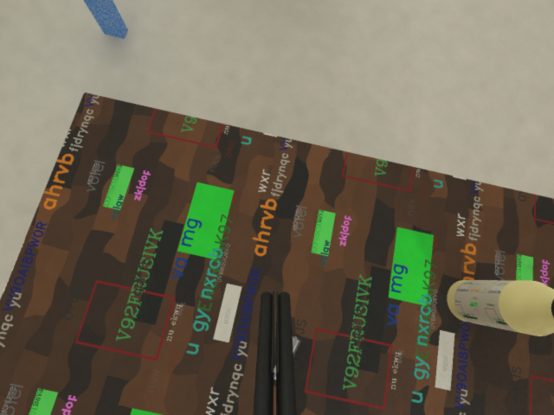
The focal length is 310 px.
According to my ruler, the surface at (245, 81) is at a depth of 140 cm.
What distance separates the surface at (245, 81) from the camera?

140 cm.

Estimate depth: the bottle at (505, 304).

31.4 cm.

